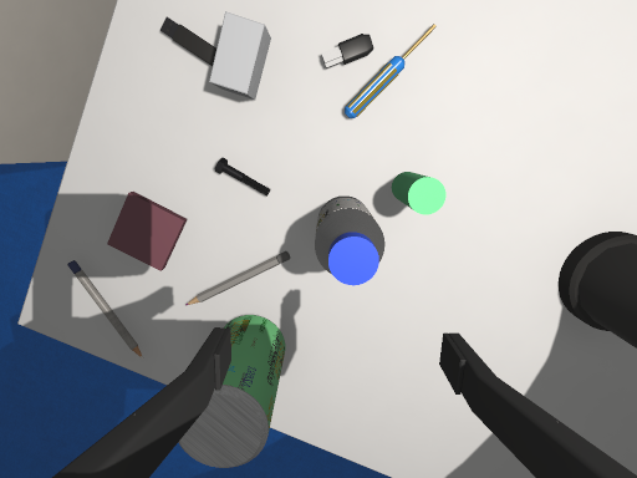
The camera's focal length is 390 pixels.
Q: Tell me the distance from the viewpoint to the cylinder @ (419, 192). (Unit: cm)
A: 27.4cm
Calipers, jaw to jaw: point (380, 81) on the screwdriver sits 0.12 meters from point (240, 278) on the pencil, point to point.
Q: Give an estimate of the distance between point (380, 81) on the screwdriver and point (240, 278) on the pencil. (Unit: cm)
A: 12cm
